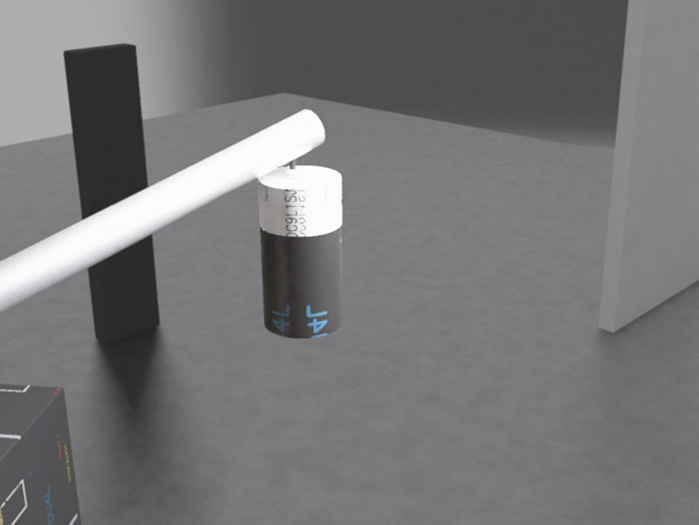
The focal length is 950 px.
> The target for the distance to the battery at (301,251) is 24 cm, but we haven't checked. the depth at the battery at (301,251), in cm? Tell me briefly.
Close to 29 cm.
